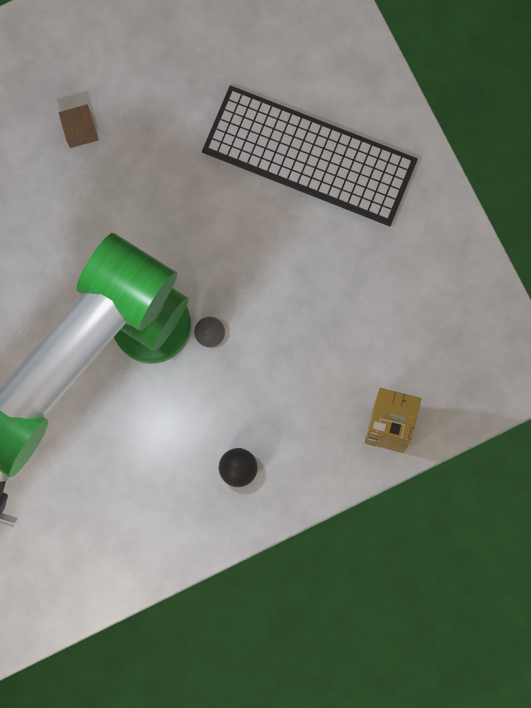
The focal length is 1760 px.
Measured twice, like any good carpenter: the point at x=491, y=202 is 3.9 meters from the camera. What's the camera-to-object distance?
3.9 meters

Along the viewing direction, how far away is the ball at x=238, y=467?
2.9 meters

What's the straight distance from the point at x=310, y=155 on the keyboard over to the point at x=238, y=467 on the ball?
0.6 meters

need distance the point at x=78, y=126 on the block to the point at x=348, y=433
0.7 meters

